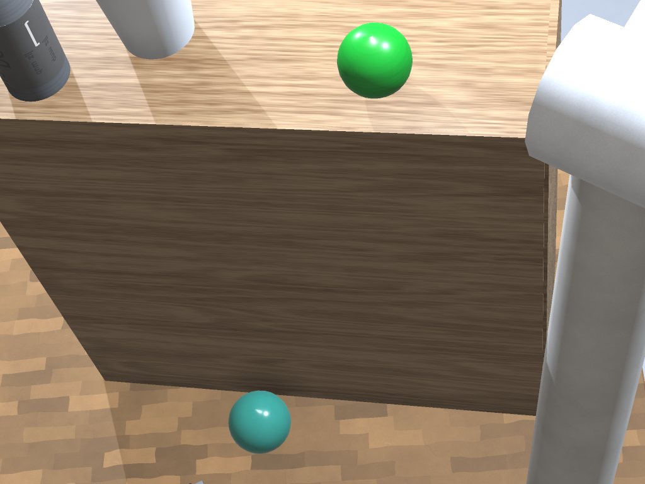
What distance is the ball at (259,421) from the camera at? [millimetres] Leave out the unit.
1283
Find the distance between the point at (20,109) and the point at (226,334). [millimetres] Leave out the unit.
363
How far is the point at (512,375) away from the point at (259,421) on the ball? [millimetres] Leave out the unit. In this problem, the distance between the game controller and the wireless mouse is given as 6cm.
265
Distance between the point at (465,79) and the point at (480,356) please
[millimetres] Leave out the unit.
361
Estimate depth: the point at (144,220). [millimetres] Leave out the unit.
1092
